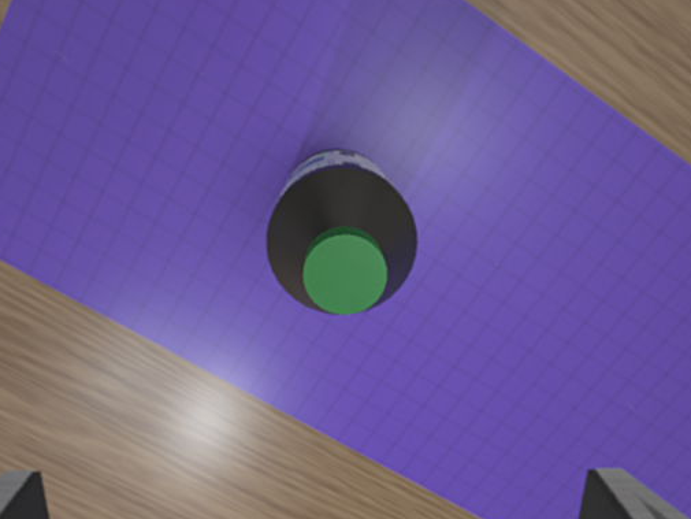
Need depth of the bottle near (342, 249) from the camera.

18.6 cm

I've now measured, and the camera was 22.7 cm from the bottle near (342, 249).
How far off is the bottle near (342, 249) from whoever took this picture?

22.7 cm

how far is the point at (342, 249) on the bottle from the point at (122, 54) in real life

24.8 cm

